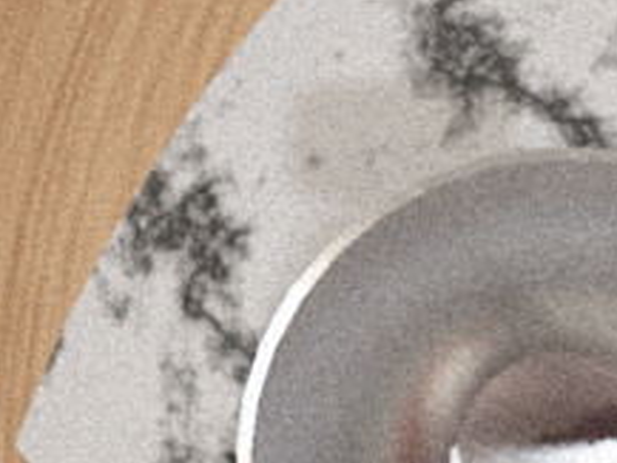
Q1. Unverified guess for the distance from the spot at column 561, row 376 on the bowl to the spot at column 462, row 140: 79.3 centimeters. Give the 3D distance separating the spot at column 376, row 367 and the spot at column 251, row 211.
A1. 7.7 centimeters

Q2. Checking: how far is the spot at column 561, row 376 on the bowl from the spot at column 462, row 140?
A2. 8.3 centimeters

